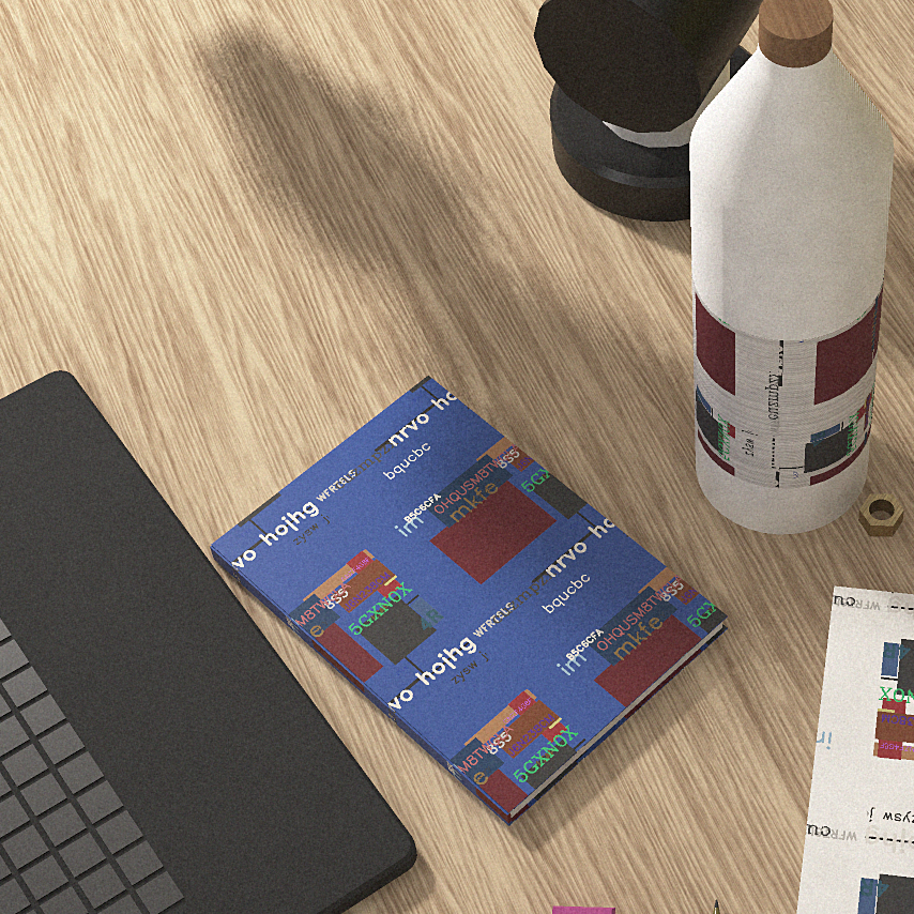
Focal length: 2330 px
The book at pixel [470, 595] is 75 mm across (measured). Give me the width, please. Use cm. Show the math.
True size ≈ 7.5 cm (your figure)
Answer: 7.5 cm
